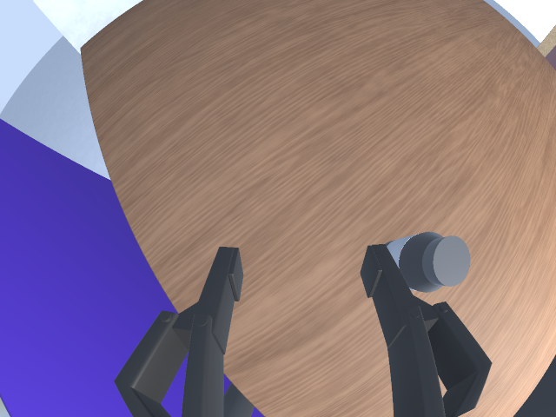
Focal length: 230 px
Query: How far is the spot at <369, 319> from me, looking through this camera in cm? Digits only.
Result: 18.5
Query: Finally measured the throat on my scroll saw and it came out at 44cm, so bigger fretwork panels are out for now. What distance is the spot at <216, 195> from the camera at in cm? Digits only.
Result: 22.2
